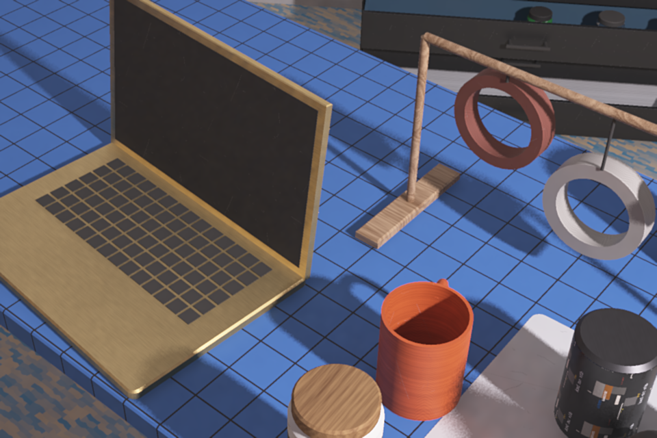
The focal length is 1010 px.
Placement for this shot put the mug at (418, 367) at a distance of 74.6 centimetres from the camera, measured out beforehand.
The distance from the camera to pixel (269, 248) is 91 centimetres.
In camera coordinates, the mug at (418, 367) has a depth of 74.6 centimetres.
